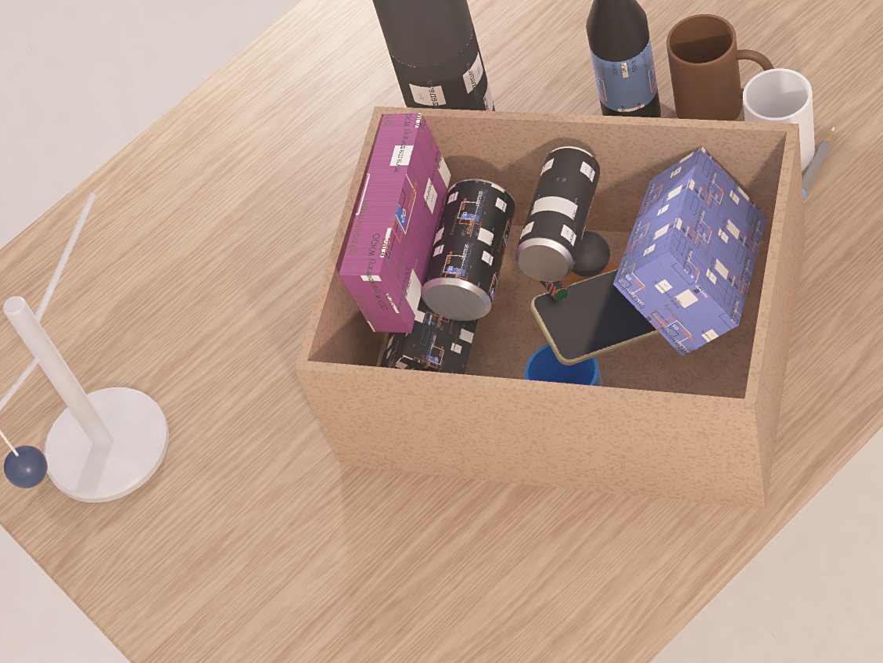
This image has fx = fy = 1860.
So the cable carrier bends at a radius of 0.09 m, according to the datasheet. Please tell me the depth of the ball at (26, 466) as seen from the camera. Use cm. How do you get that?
True size ≈ 3.9 cm
Edges: (4, 466), (47, 466)
Size in pixels = 47 - 4 = 43 px
Distance from the camera = focal length × true size / size in pixels = 1860 × 3.9 / 43 = 168.7 cm
